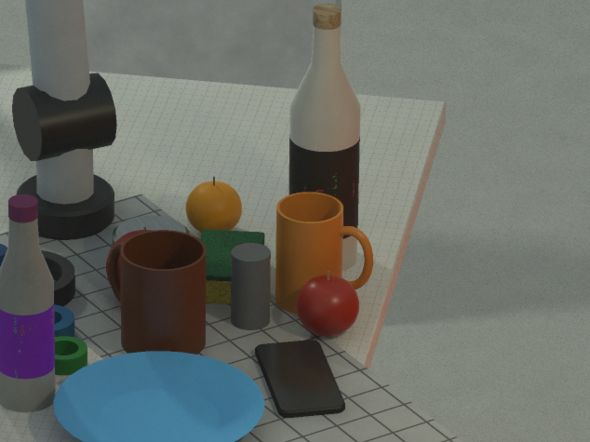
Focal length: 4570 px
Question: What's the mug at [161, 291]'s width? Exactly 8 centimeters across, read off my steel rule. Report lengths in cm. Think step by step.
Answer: Physical size = 8.0 cm, as given
So the width is 8.0 cm.
